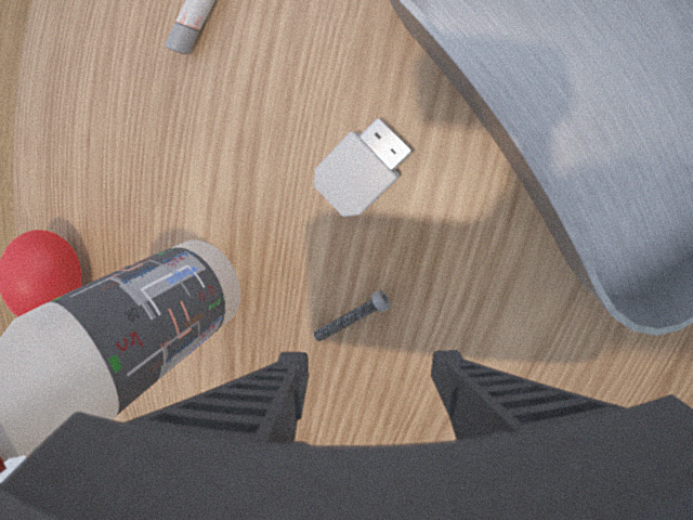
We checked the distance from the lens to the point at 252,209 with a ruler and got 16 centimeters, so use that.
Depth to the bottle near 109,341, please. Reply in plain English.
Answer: Seen from the camera, the bottle near 109,341 lies at a depth of 9.7 centimeters.
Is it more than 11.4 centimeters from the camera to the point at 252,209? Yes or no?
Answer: yes
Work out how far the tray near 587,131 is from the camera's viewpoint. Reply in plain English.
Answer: Measured from the camera, the tray near 587,131 is 11.1 centimeters away.
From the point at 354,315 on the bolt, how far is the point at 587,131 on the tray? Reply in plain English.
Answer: Measured in 3D, the distance from the point at 354,315 on the bolt to the point at 587,131 on the tray is 12.4 centimeters.
